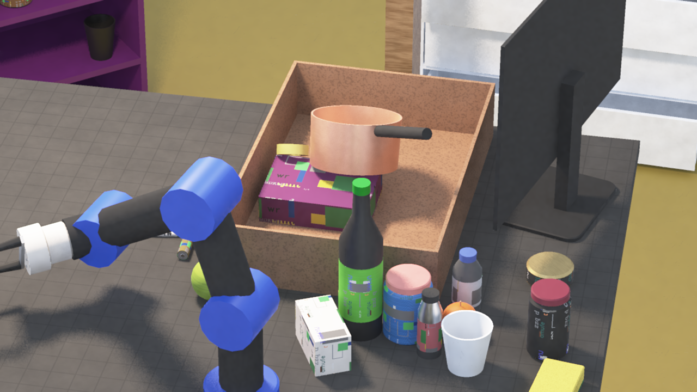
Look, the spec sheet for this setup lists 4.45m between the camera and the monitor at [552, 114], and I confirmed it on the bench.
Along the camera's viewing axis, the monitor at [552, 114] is 4.45m out.
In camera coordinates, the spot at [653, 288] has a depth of 5.9m.
